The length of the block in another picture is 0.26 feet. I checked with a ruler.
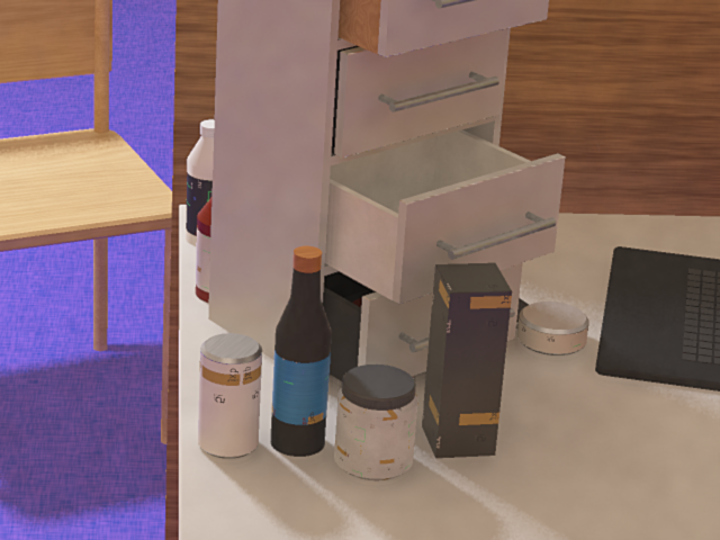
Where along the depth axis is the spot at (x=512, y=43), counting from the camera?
Approximately 9.3 feet

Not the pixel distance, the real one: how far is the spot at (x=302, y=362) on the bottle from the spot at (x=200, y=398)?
Approximately 0.4 feet

